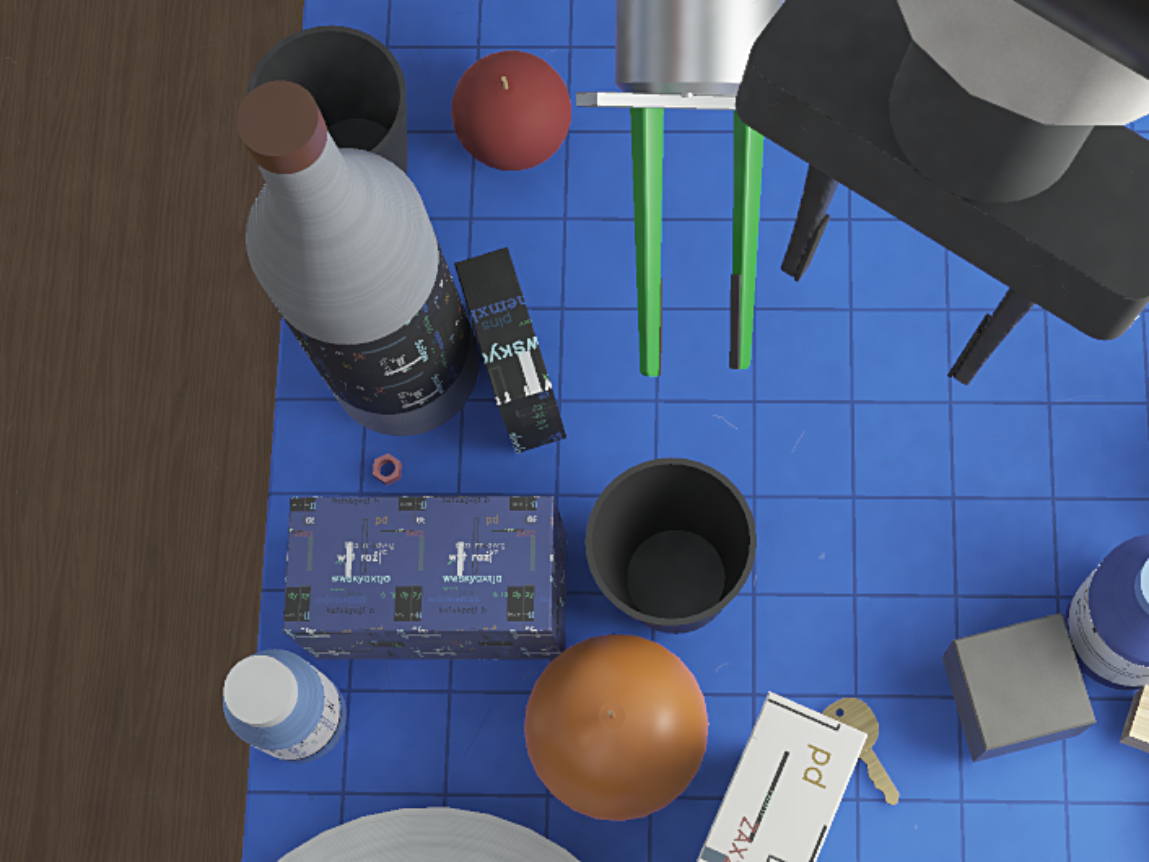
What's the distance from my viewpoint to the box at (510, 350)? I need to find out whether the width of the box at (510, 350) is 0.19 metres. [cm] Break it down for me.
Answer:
Actual size ≈ 2.5 cm
Opposite edges: (484, 358), (536, 342)
Size in the image = √((536 − 484)² + (358 − 342)²) = 54 px
Focal length ≈ 2030 px
Distance = focal length × actual size ÷ size in the image = 2030 × 2.5 ÷ 54 = 94.0 cm
